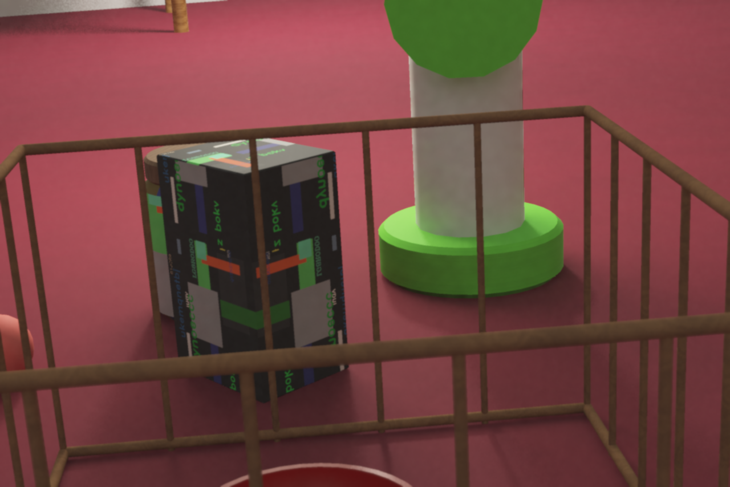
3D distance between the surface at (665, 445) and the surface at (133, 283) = 598 mm
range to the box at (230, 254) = 635 mm
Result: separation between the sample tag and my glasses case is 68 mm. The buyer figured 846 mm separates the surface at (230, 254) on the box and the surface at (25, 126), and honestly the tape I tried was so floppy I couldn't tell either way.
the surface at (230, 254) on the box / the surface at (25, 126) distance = 888 mm
